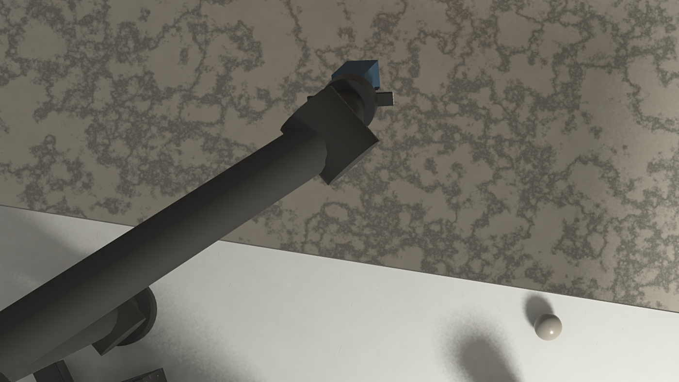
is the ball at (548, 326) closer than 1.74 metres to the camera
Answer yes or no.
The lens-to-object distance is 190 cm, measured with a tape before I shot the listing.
no
